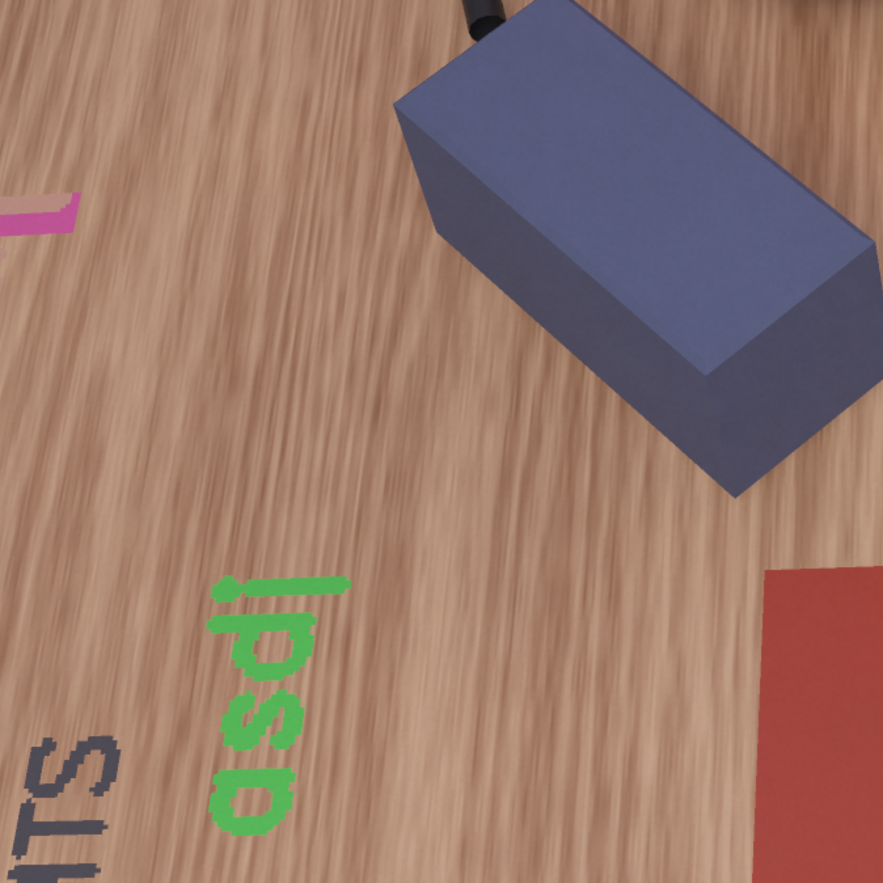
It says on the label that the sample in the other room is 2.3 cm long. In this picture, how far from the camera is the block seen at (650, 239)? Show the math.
Real size ≈ 7.5 cm
Opposite edges: (455, 58), (847, 408)
Size in the image = sqrt((847 - 455)^2 + (408 - 58)^2) = 526 px
Focal length ≈ 3080 px
Depth = focal length * real size / size in the image = 3080 * 7.5 / 526 = 43.9 cm
